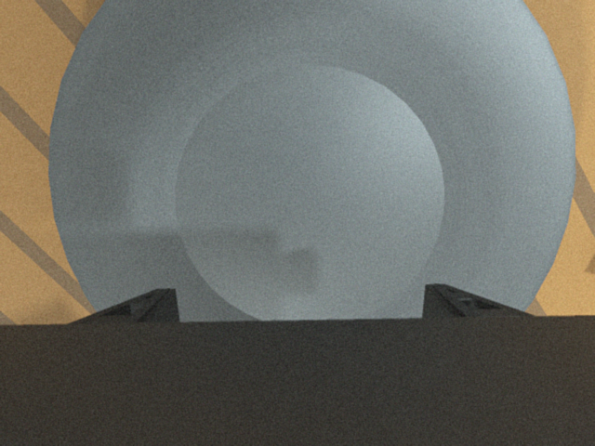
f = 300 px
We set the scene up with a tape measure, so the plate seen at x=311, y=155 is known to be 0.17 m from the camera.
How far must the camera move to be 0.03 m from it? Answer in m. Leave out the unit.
0.14
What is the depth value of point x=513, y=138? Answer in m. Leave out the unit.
0.156
